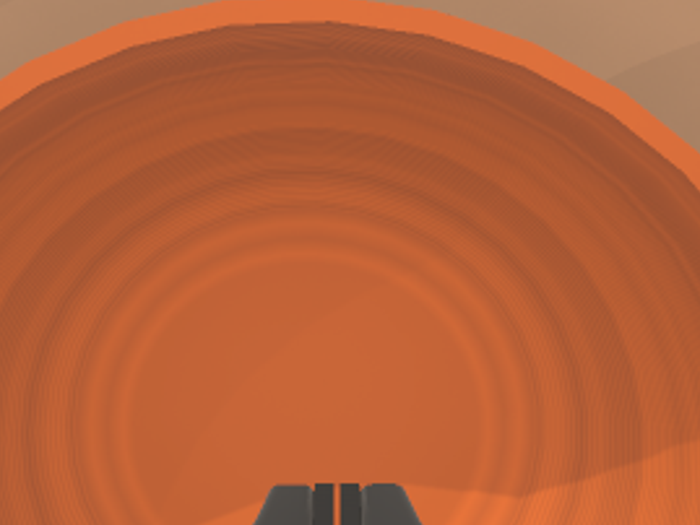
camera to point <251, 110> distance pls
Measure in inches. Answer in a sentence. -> The range from the camera to point <251, 110> is 5.7 inches.
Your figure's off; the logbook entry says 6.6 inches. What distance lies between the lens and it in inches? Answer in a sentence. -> The distance between the lens and point <251, 110> is 6.6 inches.
